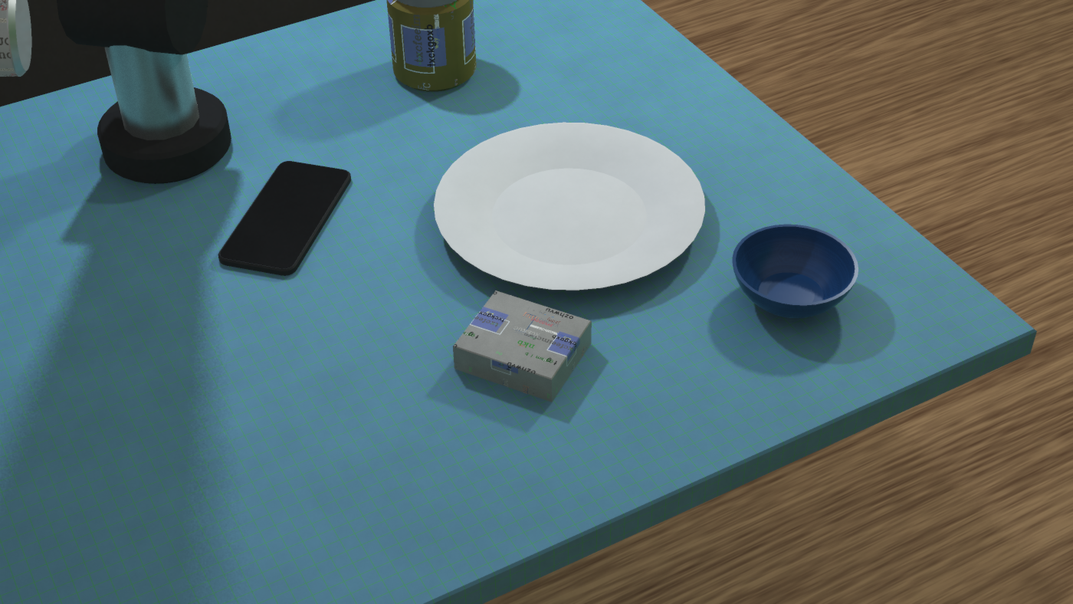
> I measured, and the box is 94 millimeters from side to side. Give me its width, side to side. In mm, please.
94 millimeters
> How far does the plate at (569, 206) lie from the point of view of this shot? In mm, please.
~1334 millimeters
